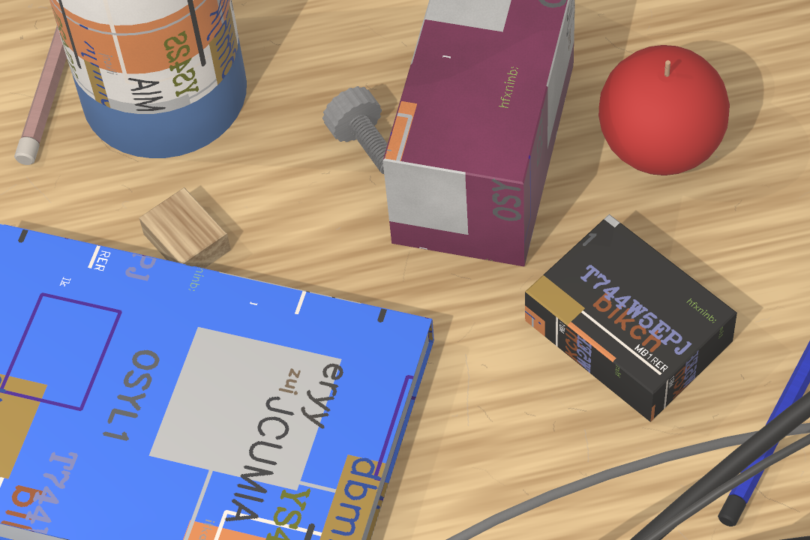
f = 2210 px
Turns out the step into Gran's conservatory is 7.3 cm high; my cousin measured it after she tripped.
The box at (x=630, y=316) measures 8.7 cm across.
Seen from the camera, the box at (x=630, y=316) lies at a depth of 106.2 cm.
